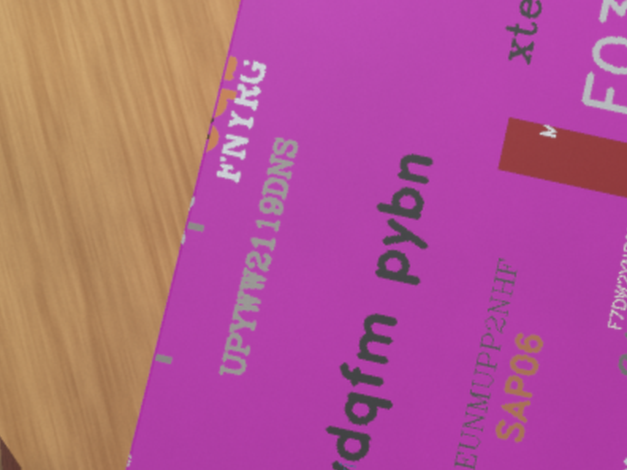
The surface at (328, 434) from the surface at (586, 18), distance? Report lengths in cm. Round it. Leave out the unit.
14
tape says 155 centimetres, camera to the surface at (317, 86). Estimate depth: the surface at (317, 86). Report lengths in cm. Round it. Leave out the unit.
155
